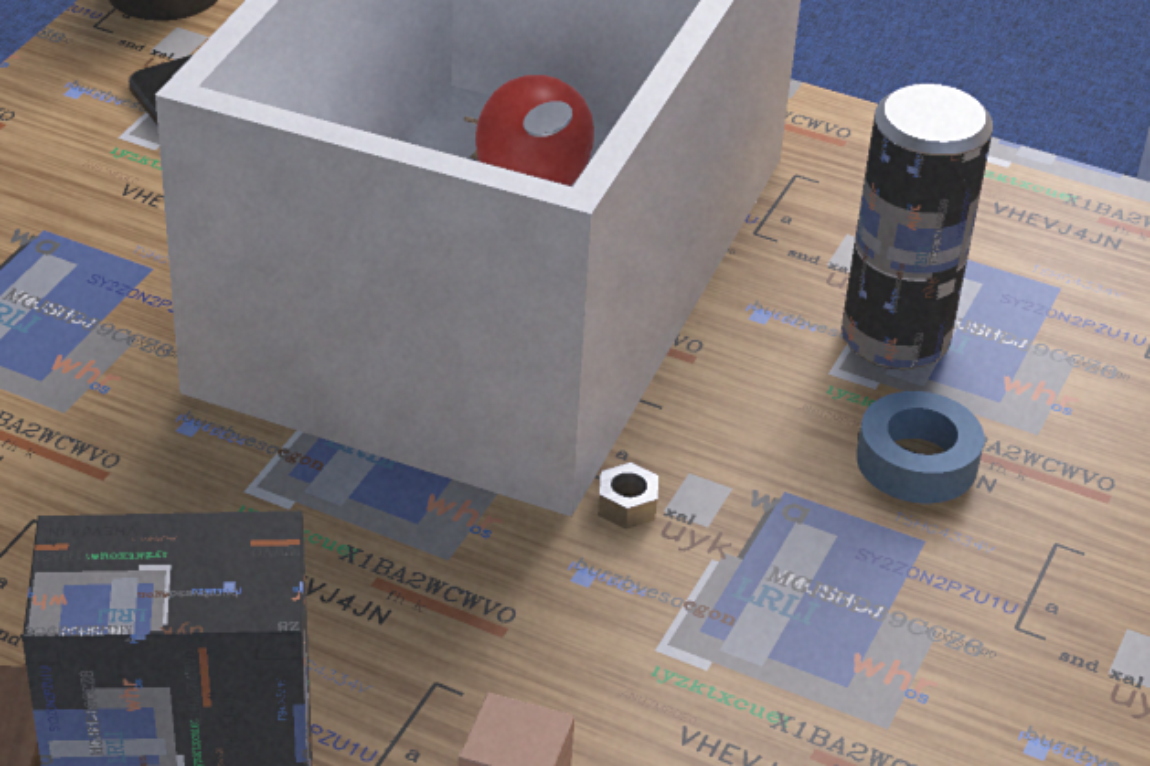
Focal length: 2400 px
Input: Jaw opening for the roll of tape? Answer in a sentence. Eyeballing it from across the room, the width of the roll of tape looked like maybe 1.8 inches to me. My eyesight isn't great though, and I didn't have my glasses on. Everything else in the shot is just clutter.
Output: Width-wise, the roll of tape comes in at 2.1 inches.
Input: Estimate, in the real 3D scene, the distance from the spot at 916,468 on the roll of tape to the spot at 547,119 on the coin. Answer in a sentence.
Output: Going straight from the spot at 916,468 on the roll of tape to the spot at 547,119 on the coin covers 10.3 inches.
